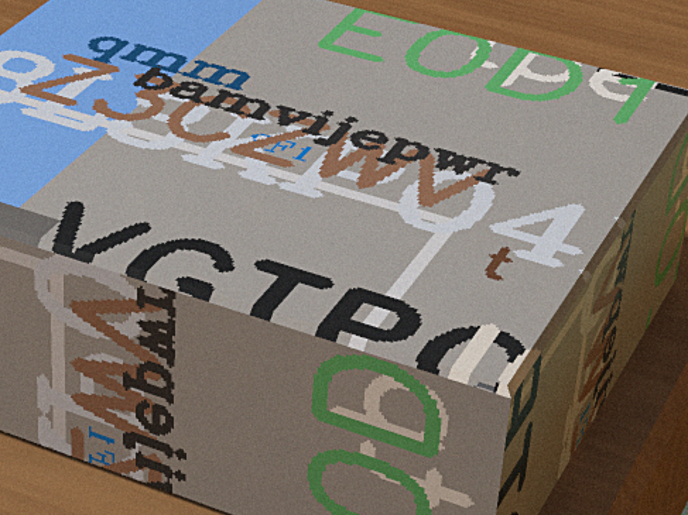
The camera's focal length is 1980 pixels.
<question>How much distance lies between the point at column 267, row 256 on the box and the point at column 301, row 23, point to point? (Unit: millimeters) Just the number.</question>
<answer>56</answer>
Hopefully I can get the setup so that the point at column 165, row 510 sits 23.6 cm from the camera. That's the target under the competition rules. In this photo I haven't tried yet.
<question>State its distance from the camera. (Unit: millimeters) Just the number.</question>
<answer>220</answer>
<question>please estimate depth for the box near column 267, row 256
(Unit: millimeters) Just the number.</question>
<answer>211</answer>
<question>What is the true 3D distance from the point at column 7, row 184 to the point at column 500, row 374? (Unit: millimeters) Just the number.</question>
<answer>61</answer>
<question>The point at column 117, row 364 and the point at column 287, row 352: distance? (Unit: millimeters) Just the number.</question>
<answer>22</answer>
